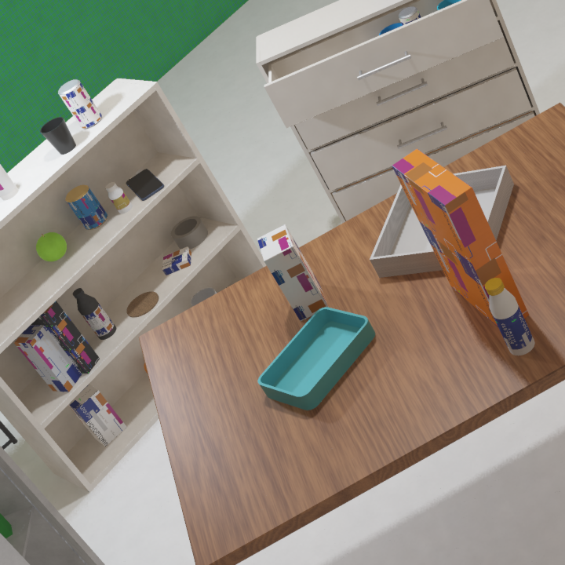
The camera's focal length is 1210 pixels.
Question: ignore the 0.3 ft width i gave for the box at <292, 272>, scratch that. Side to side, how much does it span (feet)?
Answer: 0.2

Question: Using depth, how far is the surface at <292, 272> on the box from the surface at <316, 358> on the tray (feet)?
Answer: 0.6

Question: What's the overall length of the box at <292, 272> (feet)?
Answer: 0.6

